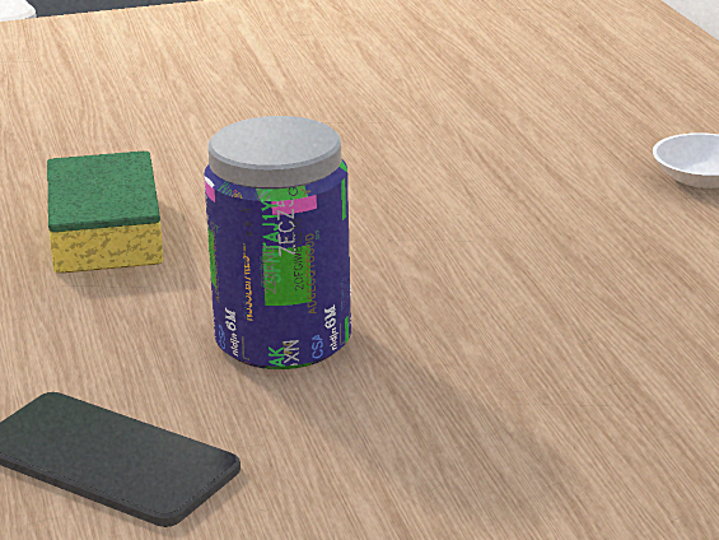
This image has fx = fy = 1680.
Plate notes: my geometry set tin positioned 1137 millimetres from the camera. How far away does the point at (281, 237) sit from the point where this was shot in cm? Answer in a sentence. The distance between the lens and the point at (281, 237) is 96.7 centimetres.
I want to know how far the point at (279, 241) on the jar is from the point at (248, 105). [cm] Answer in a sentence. The vector from the point at (279, 241) on the jar to the point at (248, 105) has a length of 45.1 centimetres.
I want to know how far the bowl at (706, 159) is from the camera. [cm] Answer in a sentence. The z-distance from the camera to the bowl at (706, 159) is 127.1 centimetres.
